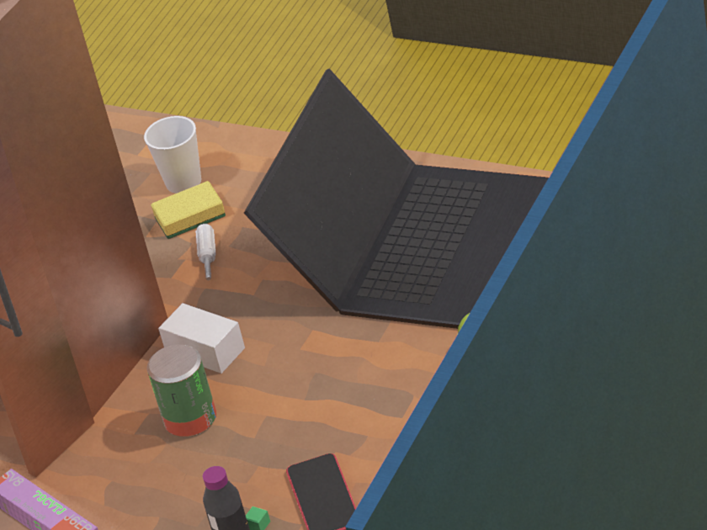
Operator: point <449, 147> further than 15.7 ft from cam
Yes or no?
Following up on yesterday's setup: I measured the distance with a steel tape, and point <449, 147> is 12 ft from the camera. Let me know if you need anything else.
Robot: no
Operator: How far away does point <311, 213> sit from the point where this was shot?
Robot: about 8.8 ft
